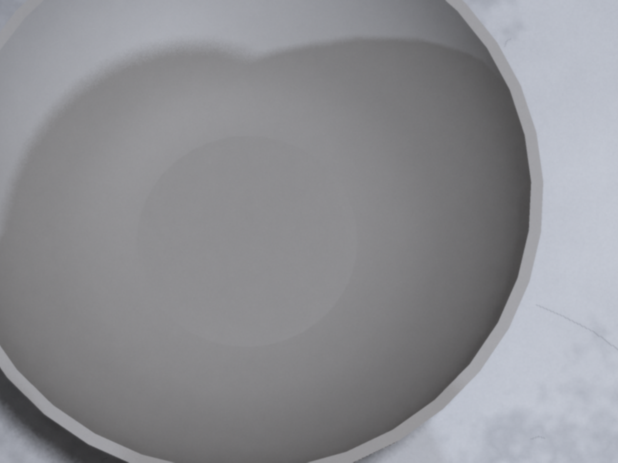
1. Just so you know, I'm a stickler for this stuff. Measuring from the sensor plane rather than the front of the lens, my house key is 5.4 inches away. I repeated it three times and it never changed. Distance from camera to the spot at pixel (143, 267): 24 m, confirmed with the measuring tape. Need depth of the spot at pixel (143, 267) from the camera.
It looks closer to 24.2 inches, so I'd double-check that 24 m.
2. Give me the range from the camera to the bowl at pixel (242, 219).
Roughly 24.4 inches
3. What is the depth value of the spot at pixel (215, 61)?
Roughly 24.6 inches
